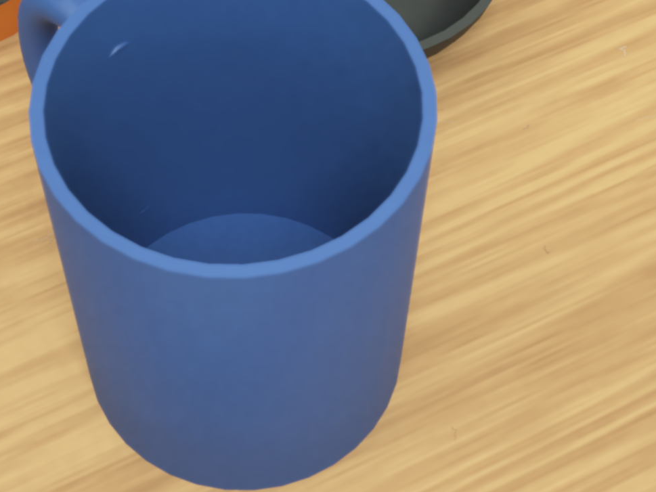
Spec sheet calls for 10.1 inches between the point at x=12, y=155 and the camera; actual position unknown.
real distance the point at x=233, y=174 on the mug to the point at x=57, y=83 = 3.6 inches.
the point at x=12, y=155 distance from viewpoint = 16.8 inches.
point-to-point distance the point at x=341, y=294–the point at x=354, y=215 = 3.6 inches.
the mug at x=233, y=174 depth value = 15.7 inches.
